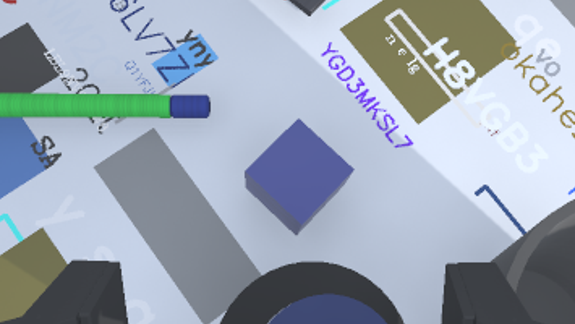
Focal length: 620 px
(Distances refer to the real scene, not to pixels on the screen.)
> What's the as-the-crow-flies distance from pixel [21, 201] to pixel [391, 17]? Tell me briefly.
I'd say 15.6 cm.
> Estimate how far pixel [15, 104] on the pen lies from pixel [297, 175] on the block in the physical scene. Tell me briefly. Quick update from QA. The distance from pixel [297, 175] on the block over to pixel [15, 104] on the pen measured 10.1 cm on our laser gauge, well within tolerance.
The answer is 10.1 cm.
